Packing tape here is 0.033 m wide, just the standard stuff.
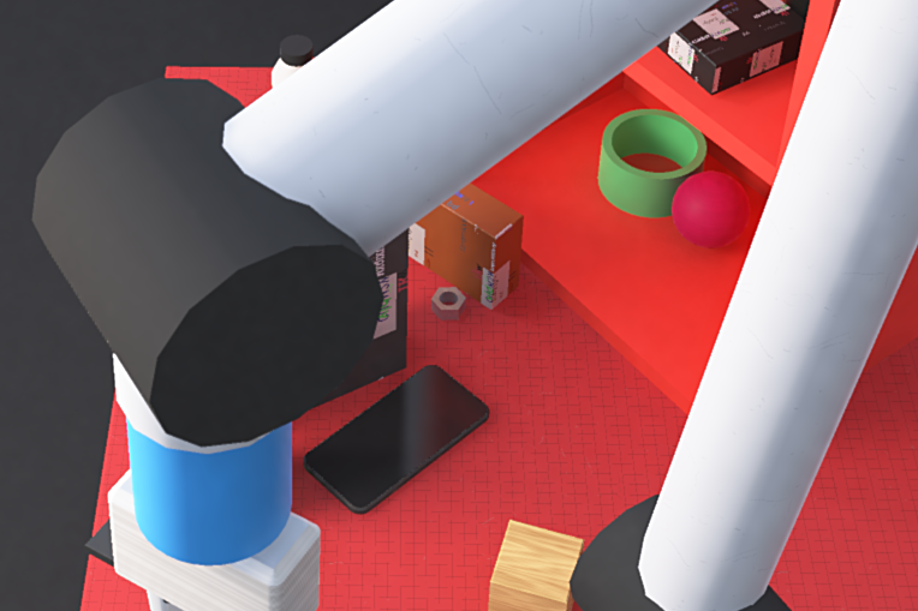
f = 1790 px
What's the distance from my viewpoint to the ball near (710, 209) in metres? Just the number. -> 1.53
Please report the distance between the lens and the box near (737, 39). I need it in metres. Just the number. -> 1.29
